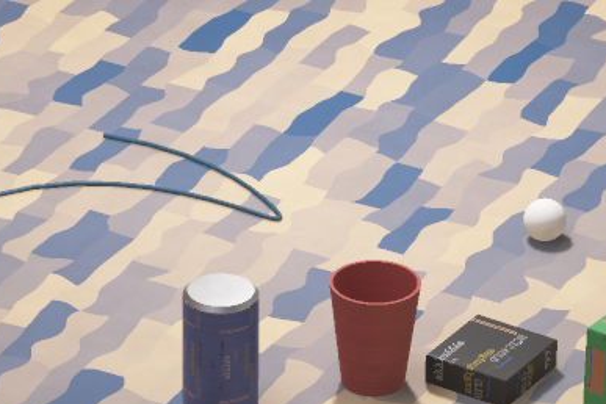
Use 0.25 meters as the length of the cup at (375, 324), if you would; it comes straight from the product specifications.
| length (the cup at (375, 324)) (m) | 0.25 |
